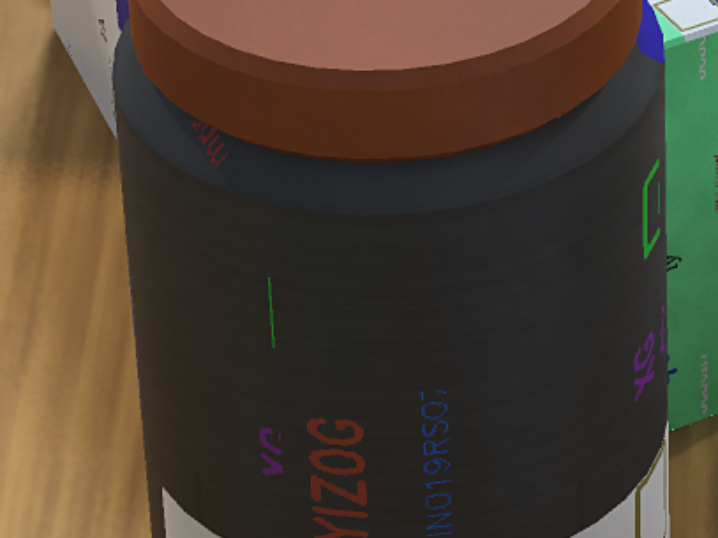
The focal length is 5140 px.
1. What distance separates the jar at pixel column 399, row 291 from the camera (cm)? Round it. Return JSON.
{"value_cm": 70}
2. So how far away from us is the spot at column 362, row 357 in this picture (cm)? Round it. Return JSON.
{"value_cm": 71}
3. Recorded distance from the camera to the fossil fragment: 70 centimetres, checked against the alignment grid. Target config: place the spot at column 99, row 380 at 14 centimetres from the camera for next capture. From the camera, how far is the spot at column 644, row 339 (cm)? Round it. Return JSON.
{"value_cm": 73}
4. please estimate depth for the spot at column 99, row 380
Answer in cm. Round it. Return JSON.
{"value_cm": 85}
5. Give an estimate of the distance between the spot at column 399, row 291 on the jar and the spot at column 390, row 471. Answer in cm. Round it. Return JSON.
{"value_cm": 3}
